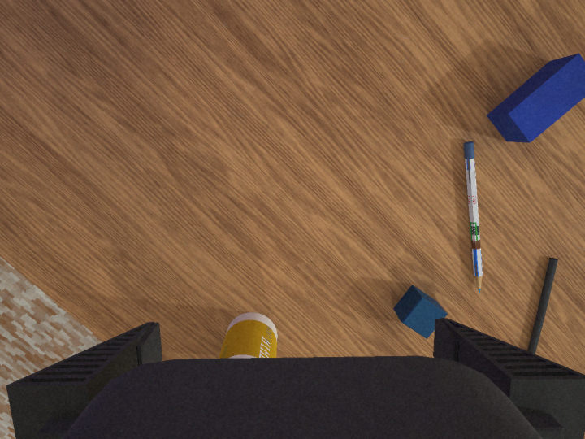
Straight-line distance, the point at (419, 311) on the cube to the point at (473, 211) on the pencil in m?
approximately 0.1 metres

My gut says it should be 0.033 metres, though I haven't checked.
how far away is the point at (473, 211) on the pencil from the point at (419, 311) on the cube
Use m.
approximately 0.1 metres

